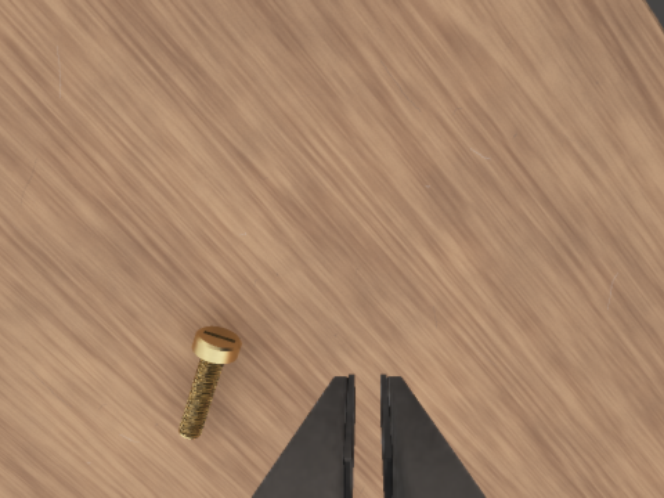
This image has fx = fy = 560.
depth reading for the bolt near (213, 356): 11 inches
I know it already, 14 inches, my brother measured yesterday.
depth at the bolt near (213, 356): 14 inches
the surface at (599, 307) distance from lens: 14 inches
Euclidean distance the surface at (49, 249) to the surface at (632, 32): 15 inches
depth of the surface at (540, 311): 14 inches
